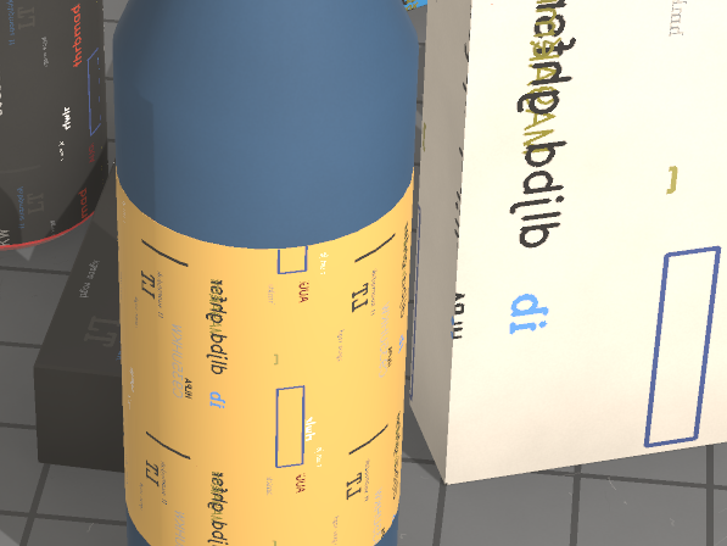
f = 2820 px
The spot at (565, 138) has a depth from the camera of 0.78 meters.
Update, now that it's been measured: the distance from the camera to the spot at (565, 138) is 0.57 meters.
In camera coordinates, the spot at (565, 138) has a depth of 0.57 meters.
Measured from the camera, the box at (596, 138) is 0.57 meters away.
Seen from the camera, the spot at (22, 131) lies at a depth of 0.66 meters.
